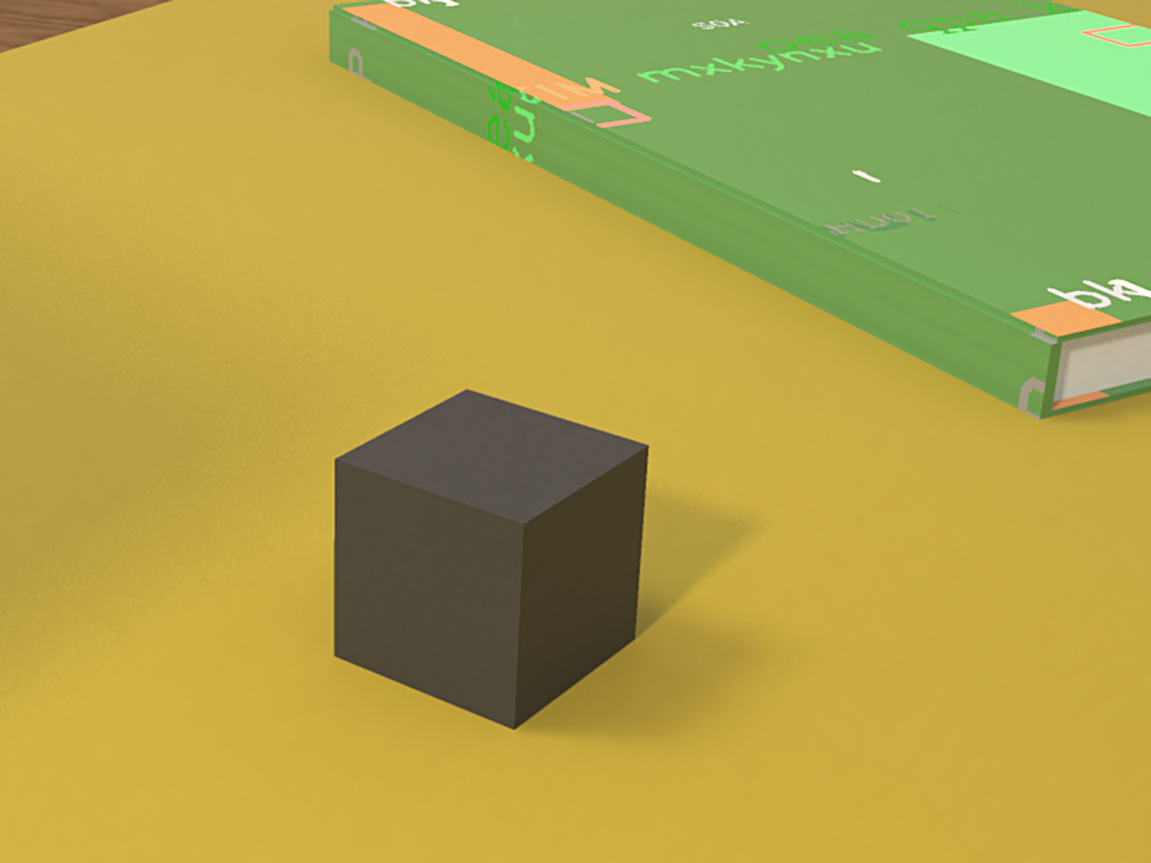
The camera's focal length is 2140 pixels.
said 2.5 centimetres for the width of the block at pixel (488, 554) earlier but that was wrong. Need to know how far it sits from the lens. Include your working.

Actual size ≈ 3.2 cm
Opposite edges: (334, 547), (639, 569)
Size in the image = √((639 - 334)² + (569 - 547)²) = 306 px
Depth = focal length · actual size / size in the image = 2140 · 3.2 / 306 = 22.4 cm
